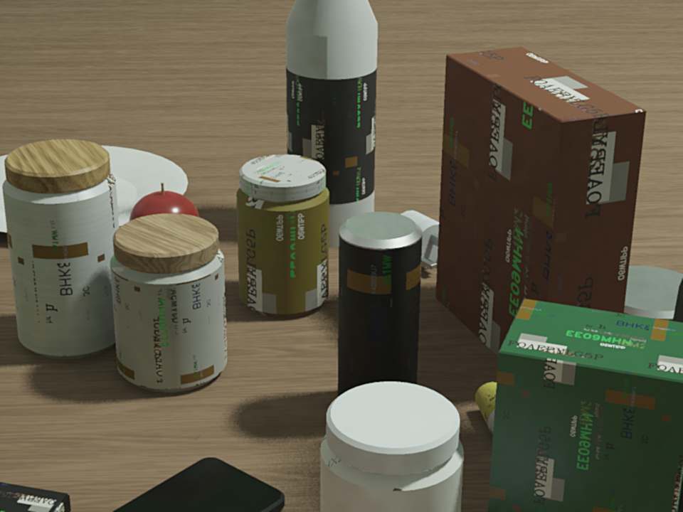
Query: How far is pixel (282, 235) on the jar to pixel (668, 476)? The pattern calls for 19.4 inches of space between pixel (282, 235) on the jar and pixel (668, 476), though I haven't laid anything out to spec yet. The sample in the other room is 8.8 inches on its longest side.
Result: About 16.8 inches.
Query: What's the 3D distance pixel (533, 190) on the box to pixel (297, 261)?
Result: About 8 inches.
